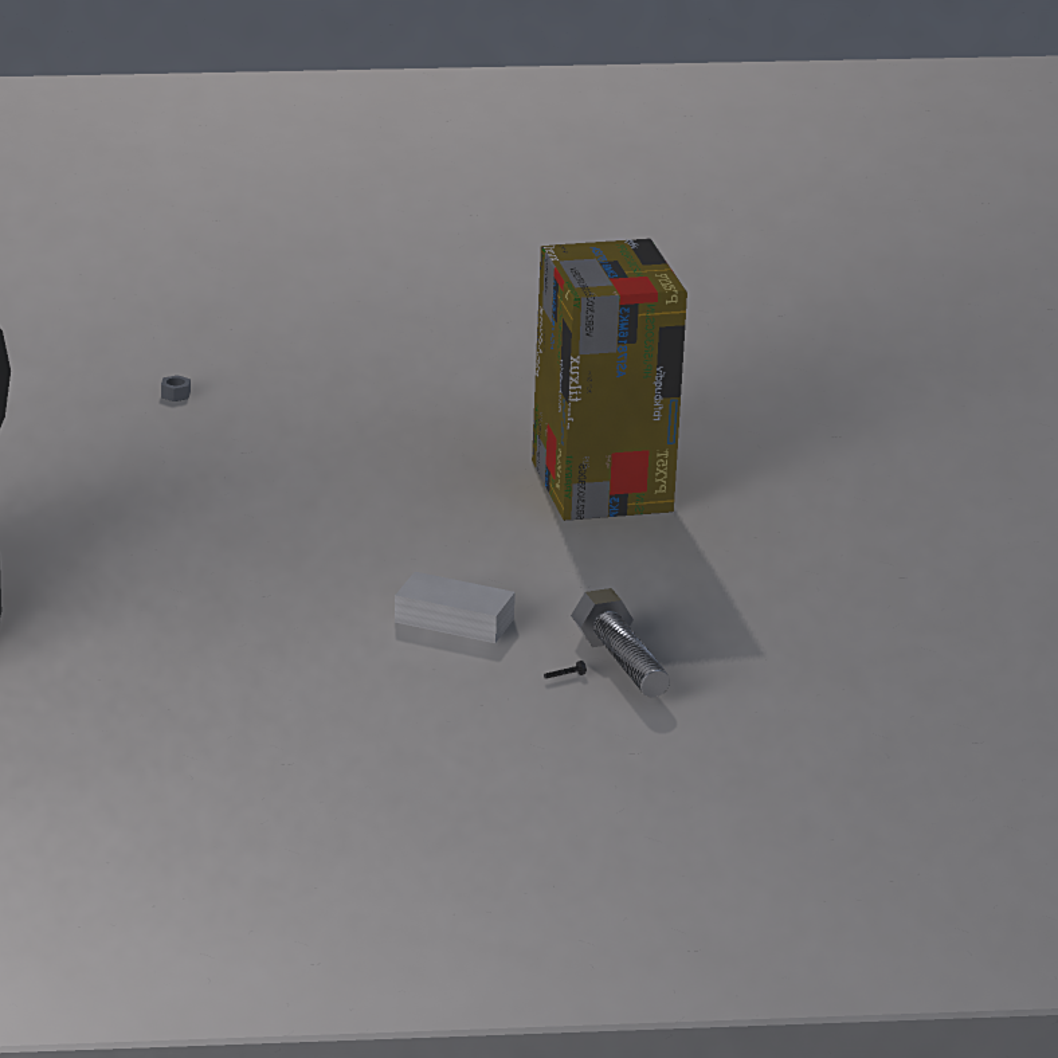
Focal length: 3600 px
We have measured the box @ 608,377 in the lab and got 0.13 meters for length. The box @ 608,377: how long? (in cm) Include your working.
Physical size ~ 13.0 cm, as given
Answer: 13.0 cm
